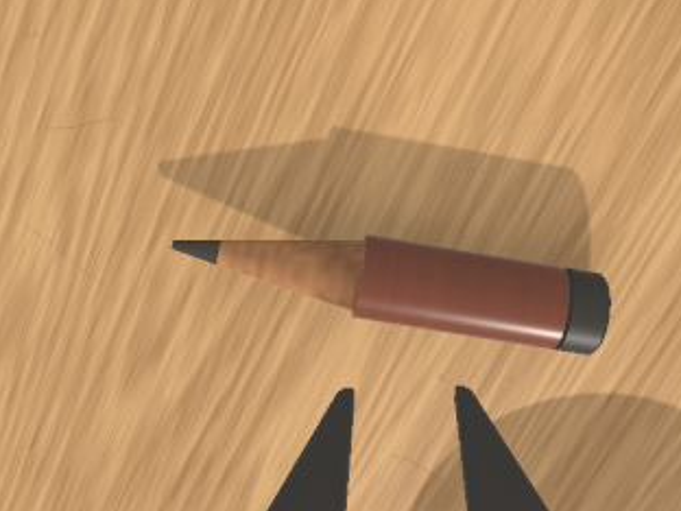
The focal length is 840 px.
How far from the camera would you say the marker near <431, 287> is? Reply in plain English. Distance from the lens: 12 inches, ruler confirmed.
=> It's 12 inches.
